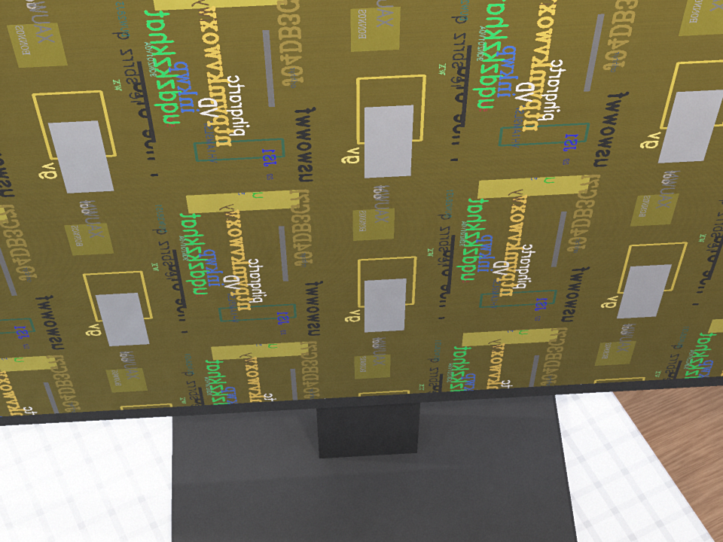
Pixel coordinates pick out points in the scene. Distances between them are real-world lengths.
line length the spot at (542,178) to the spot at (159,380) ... 0.229 m
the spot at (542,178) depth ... 0.617 m
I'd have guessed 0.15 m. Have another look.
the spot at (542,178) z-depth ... 0.617 m
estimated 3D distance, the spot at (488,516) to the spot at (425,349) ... 0.138 m
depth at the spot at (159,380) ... 0.735 m
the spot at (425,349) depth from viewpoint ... 0.726 m
